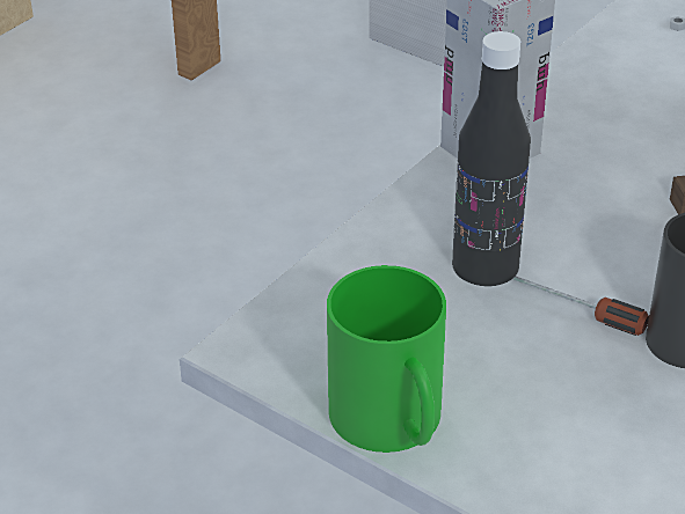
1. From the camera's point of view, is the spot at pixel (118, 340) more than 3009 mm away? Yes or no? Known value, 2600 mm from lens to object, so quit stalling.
no
